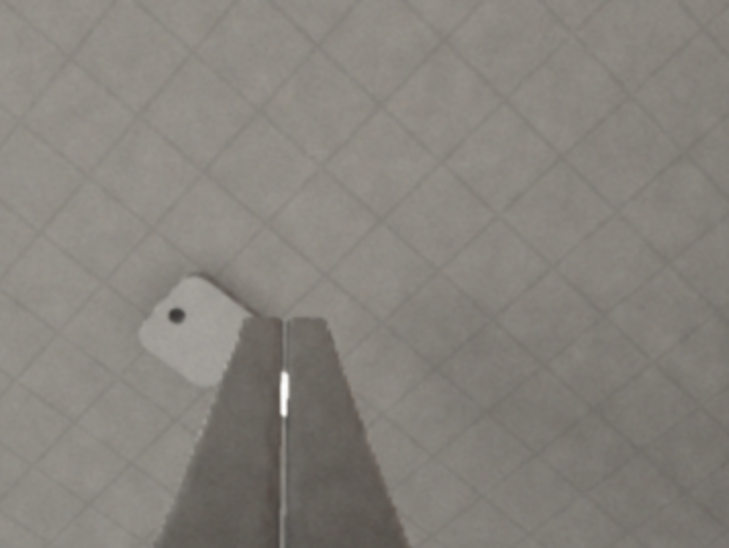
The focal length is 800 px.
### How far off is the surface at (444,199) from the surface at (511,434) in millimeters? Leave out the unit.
62

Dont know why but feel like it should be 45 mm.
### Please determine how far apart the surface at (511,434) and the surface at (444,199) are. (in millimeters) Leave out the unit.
62

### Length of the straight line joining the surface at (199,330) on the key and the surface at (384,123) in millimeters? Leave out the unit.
61

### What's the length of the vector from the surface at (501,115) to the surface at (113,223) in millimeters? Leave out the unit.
84

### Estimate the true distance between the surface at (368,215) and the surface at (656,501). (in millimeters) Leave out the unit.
104

